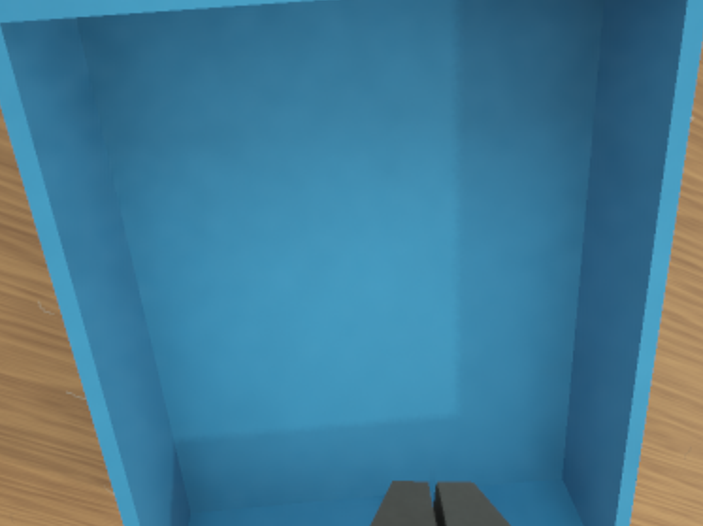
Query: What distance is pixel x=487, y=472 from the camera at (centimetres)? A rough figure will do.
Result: 20
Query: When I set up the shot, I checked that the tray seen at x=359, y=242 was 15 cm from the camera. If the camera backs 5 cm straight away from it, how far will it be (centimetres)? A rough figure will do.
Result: 20
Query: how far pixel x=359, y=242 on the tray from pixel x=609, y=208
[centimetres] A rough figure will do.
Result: 5
